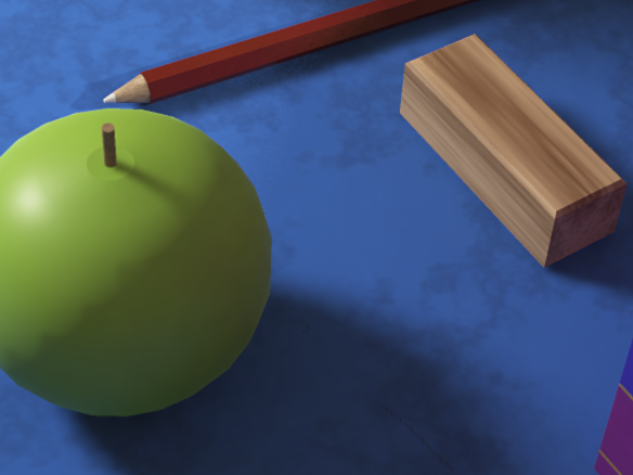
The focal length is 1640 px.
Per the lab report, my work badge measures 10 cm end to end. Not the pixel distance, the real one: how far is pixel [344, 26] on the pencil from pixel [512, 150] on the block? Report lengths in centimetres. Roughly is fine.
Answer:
7 cm
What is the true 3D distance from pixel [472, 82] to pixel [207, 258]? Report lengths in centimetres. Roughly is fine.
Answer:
11 cm
